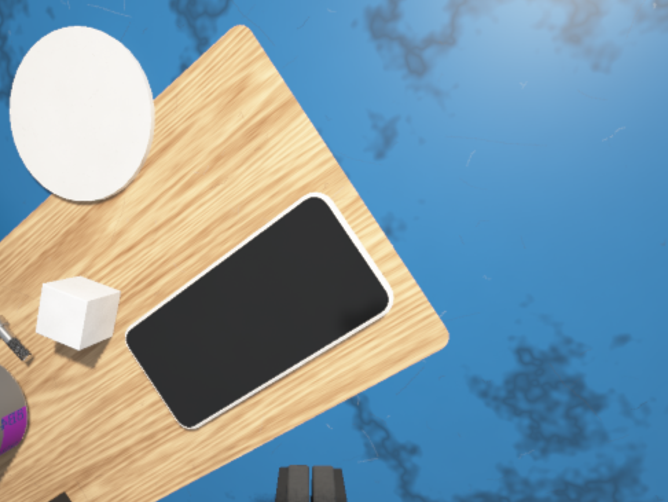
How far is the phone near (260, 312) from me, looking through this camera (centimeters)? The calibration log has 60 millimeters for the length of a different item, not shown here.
24.3 cm.

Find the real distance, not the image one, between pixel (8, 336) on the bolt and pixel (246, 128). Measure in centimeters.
About 21.3 cm, straight-line.

